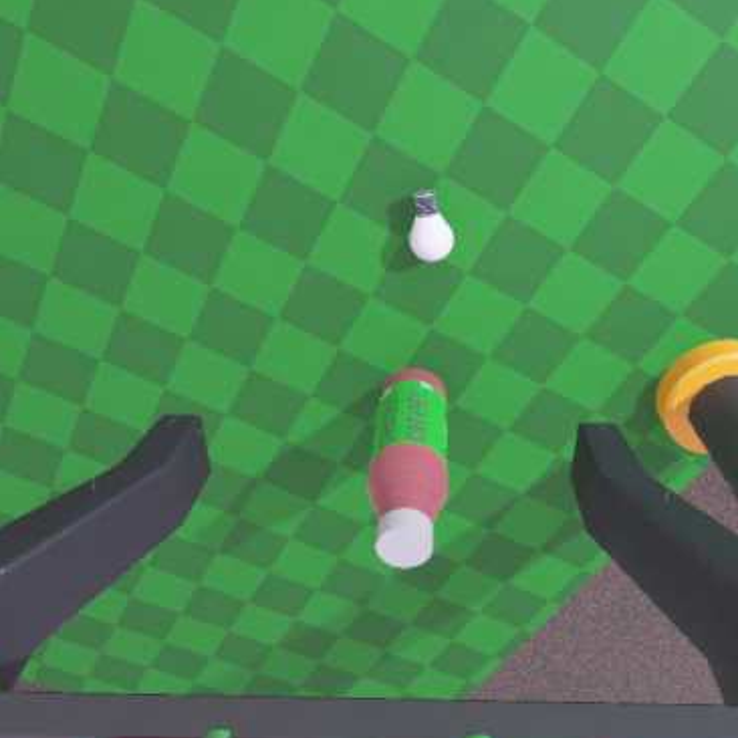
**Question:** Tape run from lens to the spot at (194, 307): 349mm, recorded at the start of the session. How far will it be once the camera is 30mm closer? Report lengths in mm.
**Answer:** 319mm

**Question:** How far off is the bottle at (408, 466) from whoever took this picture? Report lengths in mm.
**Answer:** About 285mm

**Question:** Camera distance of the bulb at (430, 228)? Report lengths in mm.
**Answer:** About 284mm

